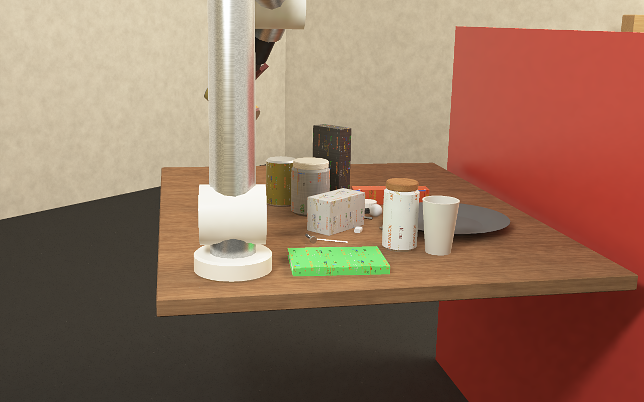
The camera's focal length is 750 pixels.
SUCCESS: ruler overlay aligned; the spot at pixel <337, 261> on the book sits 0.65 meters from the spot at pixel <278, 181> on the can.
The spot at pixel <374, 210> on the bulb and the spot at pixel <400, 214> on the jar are 0.37 meters apart.
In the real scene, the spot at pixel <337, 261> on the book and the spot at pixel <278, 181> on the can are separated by 0.65 meters, point to point.
